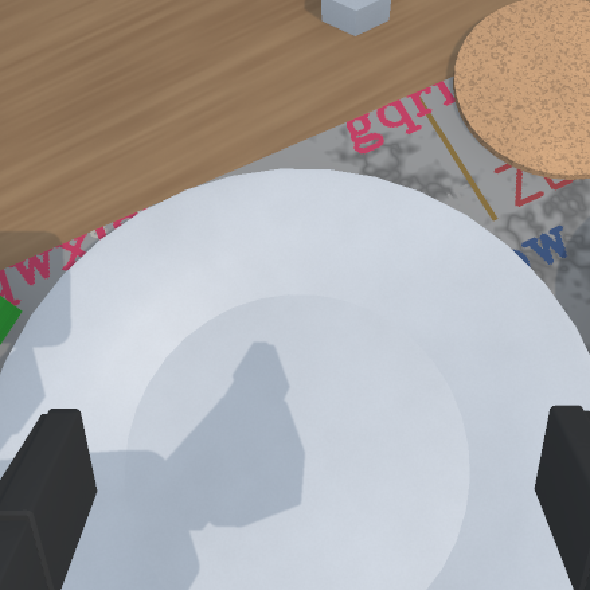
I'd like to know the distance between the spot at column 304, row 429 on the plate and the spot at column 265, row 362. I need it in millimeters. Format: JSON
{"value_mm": 30}
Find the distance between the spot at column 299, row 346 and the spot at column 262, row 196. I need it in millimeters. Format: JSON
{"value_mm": 61}
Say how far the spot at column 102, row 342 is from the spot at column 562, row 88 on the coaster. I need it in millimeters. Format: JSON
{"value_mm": 222}
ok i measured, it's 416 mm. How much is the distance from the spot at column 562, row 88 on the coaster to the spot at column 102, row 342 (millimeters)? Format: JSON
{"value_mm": 416}
